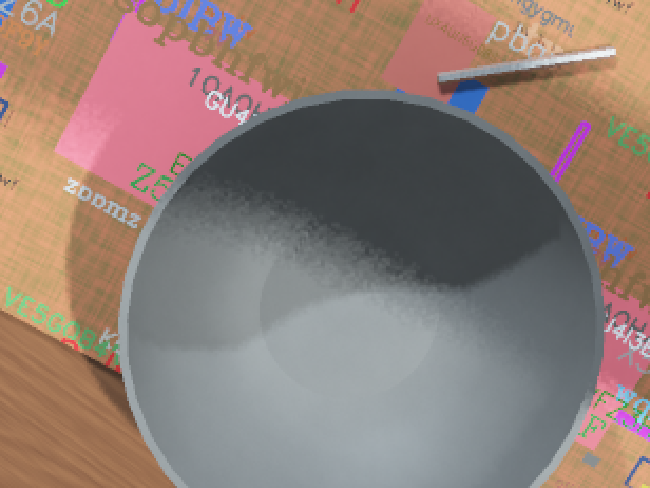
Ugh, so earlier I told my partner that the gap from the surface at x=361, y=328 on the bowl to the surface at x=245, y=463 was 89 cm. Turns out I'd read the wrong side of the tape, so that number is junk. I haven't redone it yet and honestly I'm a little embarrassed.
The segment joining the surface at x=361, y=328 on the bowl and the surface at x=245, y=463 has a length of 7 cm.
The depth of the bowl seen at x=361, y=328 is 46 cm.
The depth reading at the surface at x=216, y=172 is 41 cm.
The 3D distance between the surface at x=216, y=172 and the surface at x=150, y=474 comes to 13 cm.
